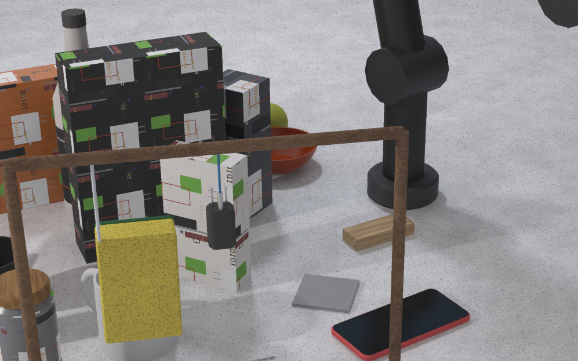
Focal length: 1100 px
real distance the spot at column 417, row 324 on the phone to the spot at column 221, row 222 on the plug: 38 centimeters
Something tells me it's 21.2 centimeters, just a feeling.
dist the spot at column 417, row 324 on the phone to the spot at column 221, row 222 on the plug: 38 centimeters
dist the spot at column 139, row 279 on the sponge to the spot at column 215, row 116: 44.1 centimeters
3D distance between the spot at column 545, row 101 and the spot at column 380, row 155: 37.1 centimeters
